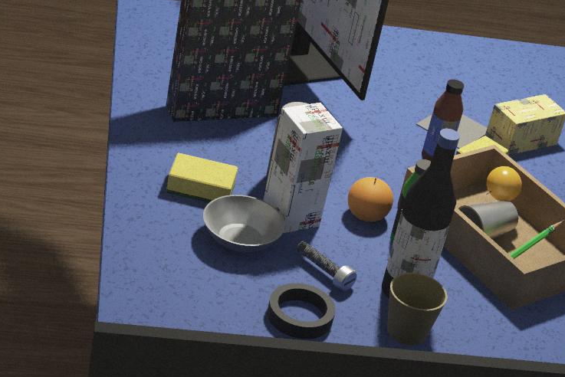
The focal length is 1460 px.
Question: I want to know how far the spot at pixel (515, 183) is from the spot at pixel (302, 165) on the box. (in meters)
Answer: 0.39 m.

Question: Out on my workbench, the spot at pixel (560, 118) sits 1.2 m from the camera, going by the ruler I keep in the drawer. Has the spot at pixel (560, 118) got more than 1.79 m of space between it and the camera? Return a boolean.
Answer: False

